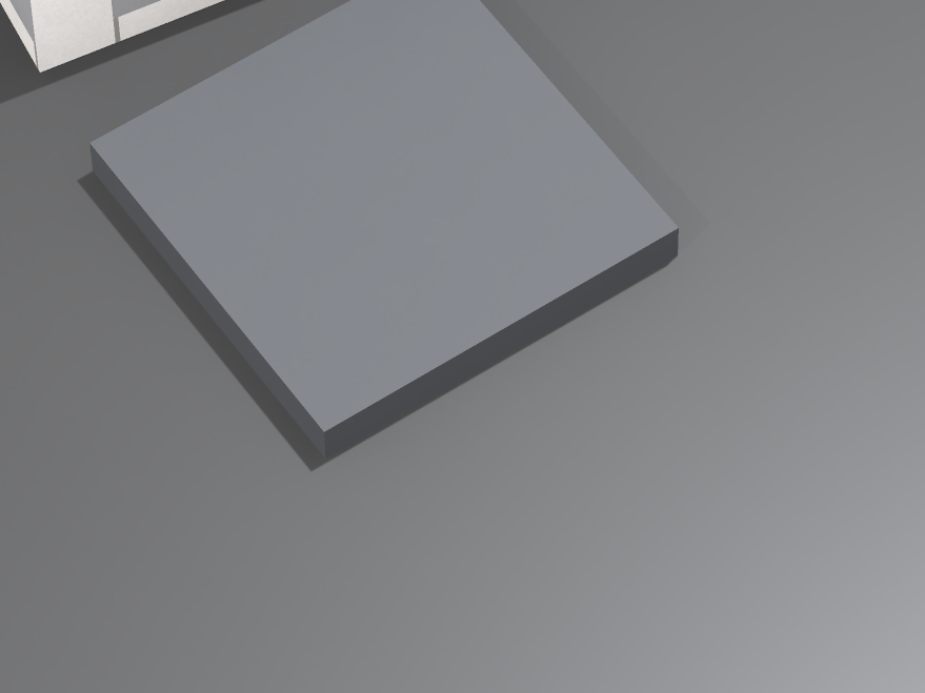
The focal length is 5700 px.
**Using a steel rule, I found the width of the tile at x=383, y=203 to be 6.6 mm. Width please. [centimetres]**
That 6.6 mm doesn't fit this picture. I'd estimate 6.6 cm.

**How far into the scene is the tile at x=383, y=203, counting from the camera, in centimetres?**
87.2 cm.

